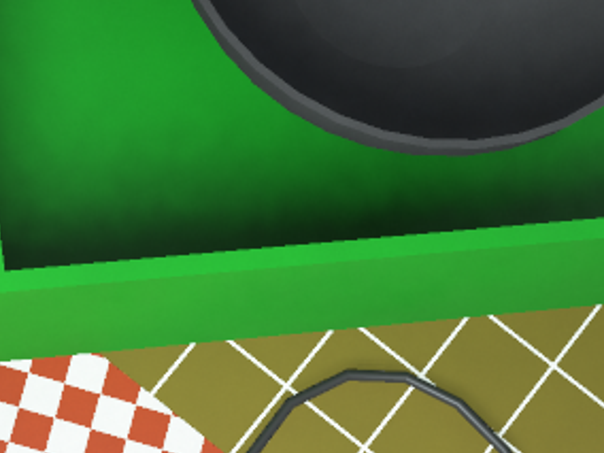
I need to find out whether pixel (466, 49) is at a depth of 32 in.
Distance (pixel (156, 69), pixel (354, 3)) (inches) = 3
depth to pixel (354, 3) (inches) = 42
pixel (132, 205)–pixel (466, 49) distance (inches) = 5
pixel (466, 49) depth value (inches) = 42
